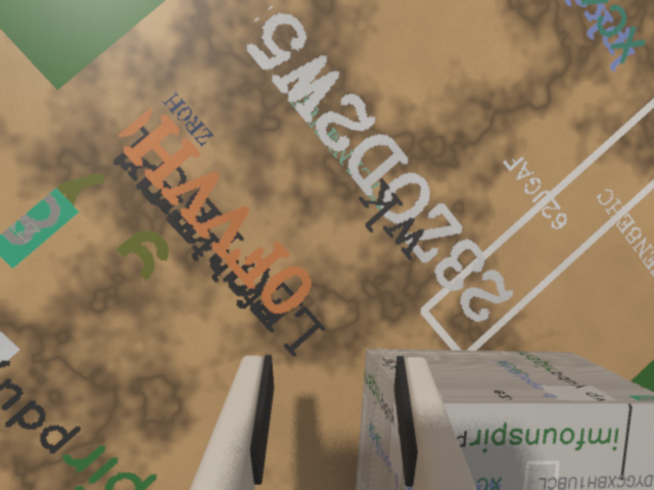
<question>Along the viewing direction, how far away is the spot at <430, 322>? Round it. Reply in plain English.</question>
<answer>Along the camera's viewing axis, the spot at <430, 322> is 20 cm out.</answer>
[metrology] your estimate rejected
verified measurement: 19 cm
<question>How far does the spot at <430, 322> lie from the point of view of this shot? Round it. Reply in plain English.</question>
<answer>The depth of the spot at <430, 322> is 19 cm.</answer>
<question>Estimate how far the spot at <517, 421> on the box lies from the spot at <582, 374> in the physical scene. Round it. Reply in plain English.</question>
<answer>The straight-line distance between the spot at <517, 421> on the box and the spot at <582, 374> is 4 cm.</answer>
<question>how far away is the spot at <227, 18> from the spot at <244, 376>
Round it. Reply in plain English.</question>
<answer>Measured point to point, the spot at <244, 376> and the spot at <227, 18> are 11 cm apart.</answer>
